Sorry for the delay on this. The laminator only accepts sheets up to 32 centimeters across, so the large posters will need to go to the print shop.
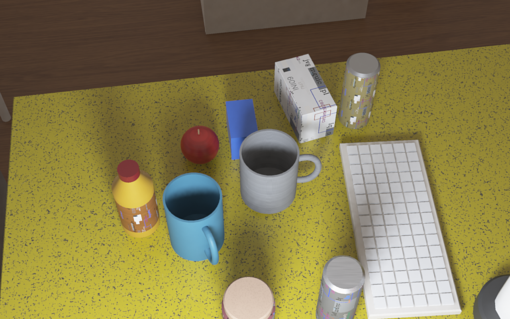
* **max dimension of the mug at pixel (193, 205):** 13.3 centimeters
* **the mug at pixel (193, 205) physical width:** 7.9 centimeters
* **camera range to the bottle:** 97.7 centimeters
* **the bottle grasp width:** 5.7 centimeters
